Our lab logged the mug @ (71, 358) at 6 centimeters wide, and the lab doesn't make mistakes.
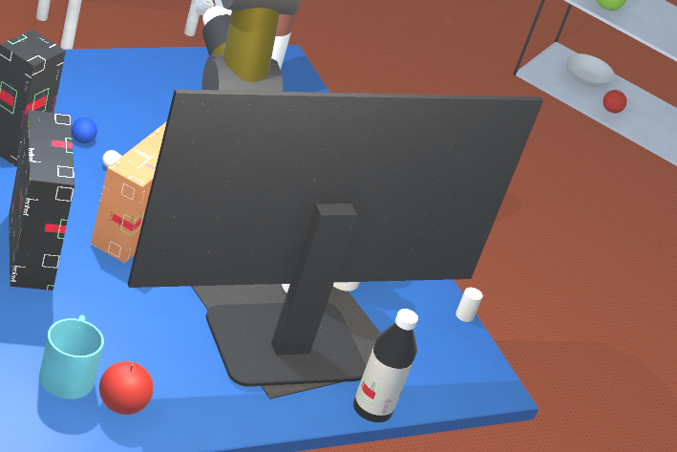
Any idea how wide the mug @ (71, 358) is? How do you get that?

Physical size ~ 6.0 cm, as given
There's nothing to calculate: the width is 6.0 cm.
